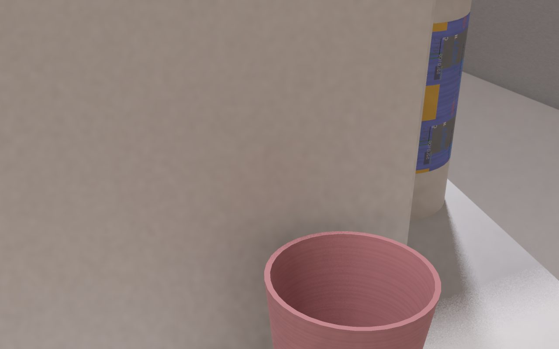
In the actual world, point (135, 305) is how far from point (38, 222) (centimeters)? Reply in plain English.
Straight-line distance, point (135, 305) to point (38, 222): 7.8 centimeters.
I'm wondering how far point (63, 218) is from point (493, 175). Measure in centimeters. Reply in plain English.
Measured in 3D, the distance from point (493, 175) to point (63, 218) is 247.3 centimeters.
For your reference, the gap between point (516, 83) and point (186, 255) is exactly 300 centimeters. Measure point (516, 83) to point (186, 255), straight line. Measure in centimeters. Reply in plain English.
As the crow flies, point (516, 83) to point (186, 255) is 300 centimeters.
